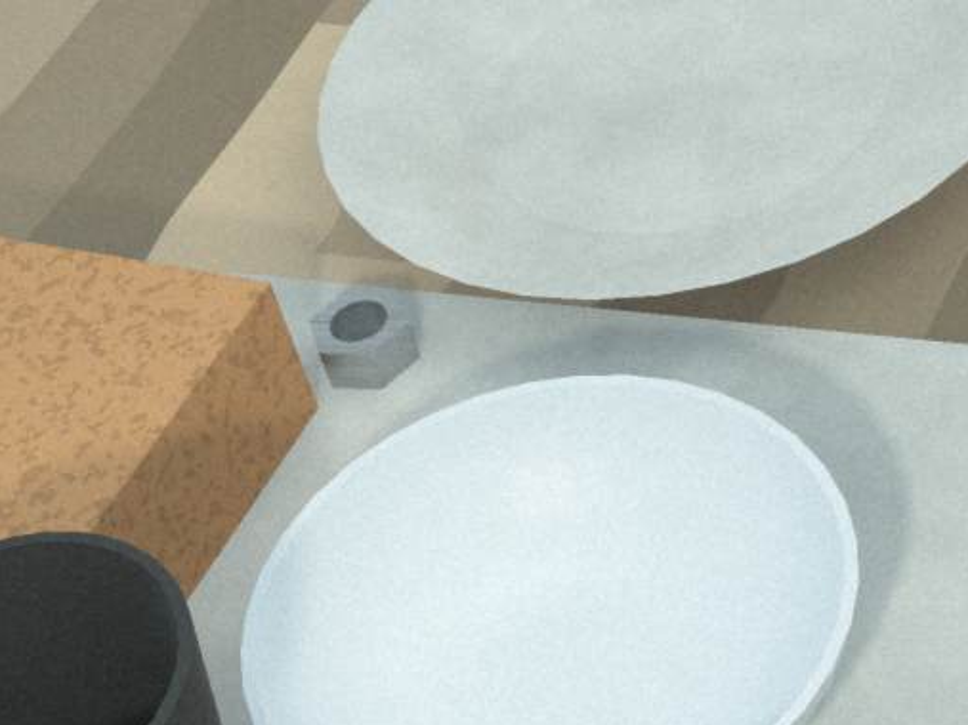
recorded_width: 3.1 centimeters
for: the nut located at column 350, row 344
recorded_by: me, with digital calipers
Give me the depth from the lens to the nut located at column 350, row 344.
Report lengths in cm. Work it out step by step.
Physical size = 3.1 cm (from the question)
Edge pixels: (319, 354), (407, 324)
Size in pixels = √((407 − 319)² + (354 − 324)²) = 93 px
Focal length ≈ 2810 px
Depth = focal length × physical size / size in pixels = 2810 × 3.1 / 93 = 93.7 cm
